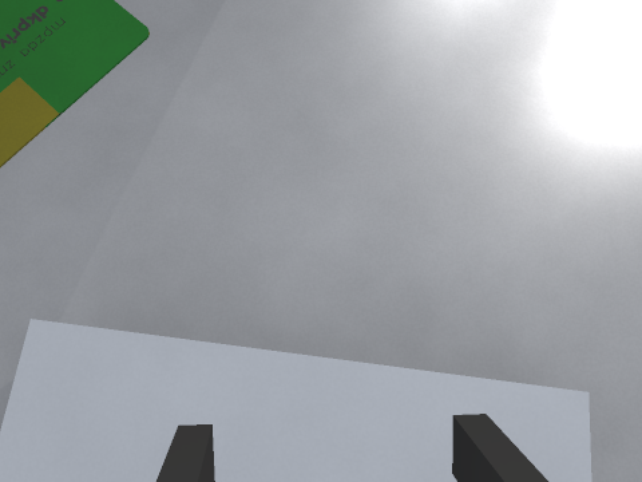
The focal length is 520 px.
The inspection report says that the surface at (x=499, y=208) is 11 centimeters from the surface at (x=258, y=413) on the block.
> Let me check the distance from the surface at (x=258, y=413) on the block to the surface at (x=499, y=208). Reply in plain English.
Using the given value, 11 centimeters.
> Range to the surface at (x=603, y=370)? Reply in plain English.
17.2 centimeters.
